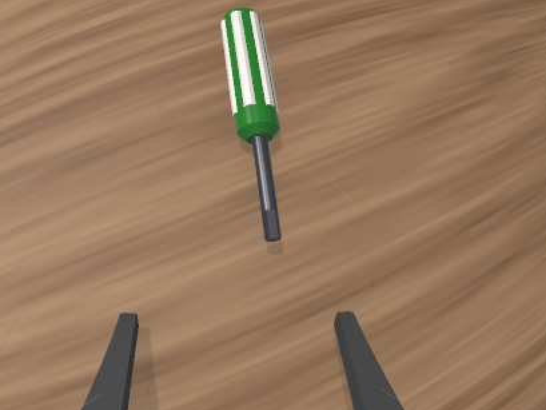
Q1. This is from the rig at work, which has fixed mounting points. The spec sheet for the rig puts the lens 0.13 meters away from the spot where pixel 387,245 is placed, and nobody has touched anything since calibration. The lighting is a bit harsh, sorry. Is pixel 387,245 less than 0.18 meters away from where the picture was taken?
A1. Yes

